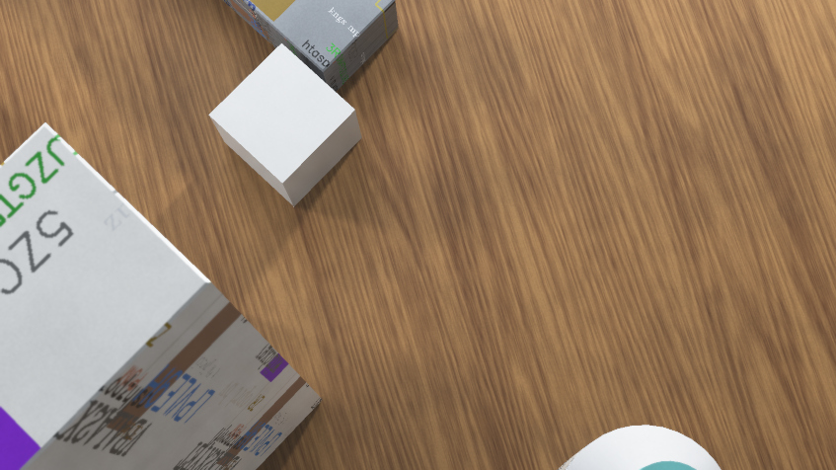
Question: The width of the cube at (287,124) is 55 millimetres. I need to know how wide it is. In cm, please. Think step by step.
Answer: Actual span = 5.5 cm (as stated)
Answer: 5.5 cm
